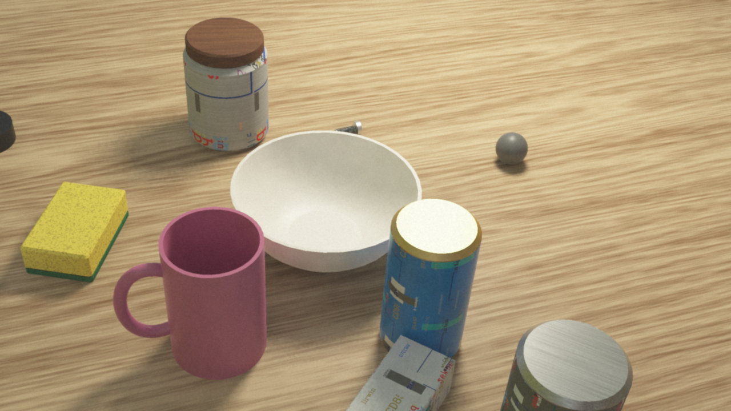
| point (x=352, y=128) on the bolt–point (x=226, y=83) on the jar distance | 14.8 cm. |
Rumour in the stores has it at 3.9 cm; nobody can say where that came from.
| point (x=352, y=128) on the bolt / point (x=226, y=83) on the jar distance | 14.8 cm. |
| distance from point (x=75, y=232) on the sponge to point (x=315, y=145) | 22.7 cm. |
